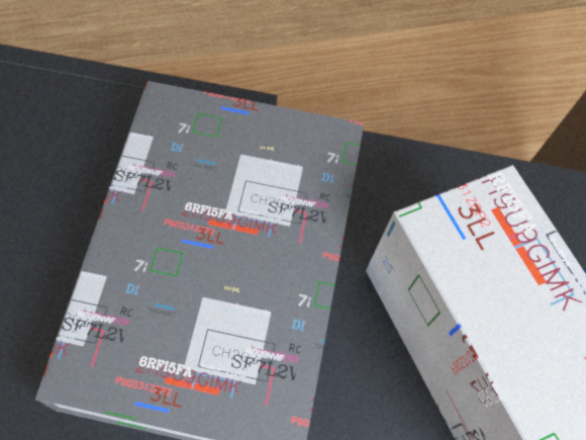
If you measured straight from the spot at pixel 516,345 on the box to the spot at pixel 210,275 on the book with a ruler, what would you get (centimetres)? 14 centimetres.
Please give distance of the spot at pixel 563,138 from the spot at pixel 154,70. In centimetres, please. 54 centimetres.
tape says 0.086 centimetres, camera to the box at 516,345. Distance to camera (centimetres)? It looks closer to 27 centimetres, so I'd double-check that 0.086 centimetres.
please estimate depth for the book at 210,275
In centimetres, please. 32 centimetres.
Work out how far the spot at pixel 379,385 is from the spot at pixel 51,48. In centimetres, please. 163 centimetres.
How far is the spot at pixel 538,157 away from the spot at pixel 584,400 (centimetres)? 59 centimetres.
